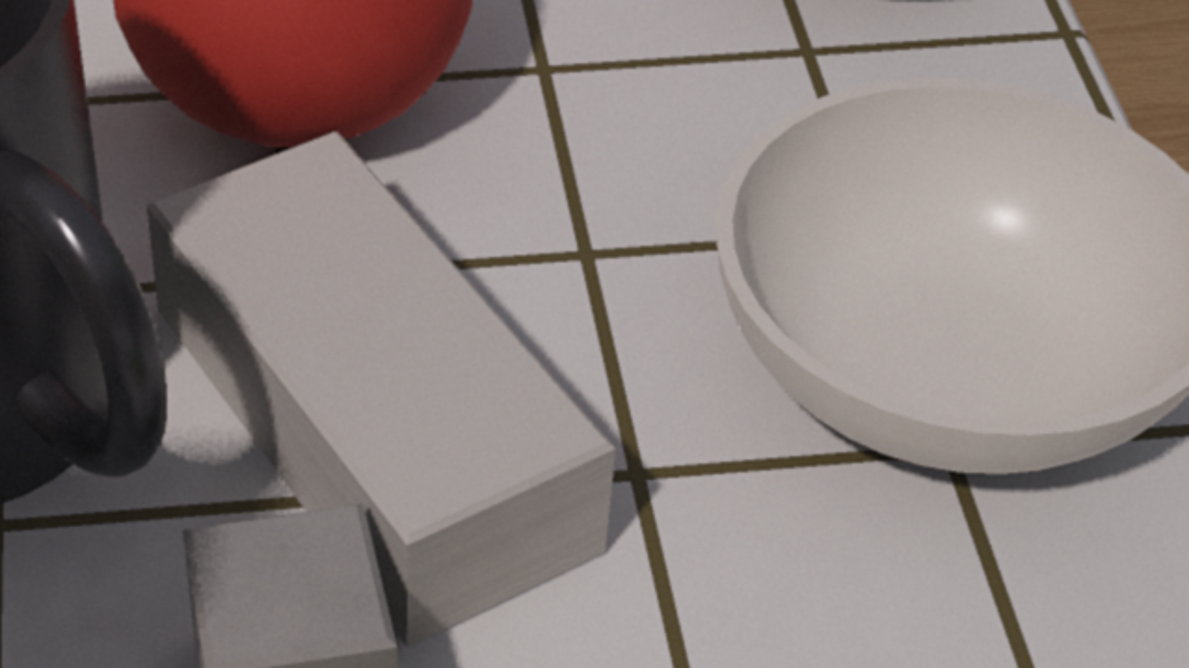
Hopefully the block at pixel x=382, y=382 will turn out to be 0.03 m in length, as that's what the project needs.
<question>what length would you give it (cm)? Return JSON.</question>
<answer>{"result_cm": 9.9}</answer>
